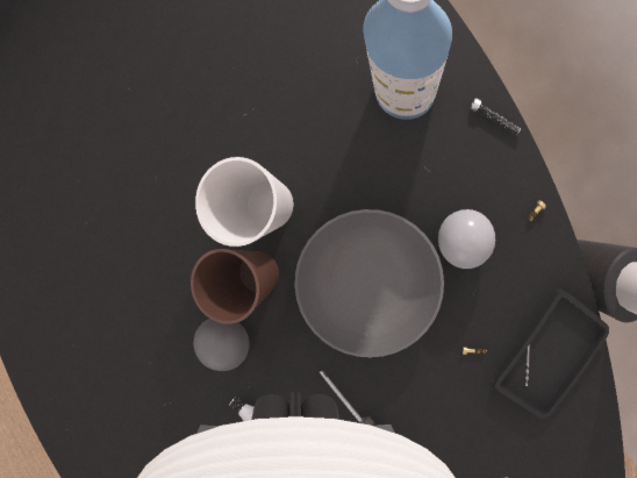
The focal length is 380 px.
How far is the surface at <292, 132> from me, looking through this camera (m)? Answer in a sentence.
The surface at <292, 132> has a depth from the camera of 0.431 metres.
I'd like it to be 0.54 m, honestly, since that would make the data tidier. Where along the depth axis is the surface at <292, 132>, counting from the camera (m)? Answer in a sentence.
Relative to the camera, the surface at <292, 132> sits at a depth of 0.431 metres.
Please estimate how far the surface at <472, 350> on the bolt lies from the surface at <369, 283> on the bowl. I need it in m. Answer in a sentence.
From the surface at <472, 350> on the bolt to the surface at <369, 283> on the bowl it is 0.145 metres.
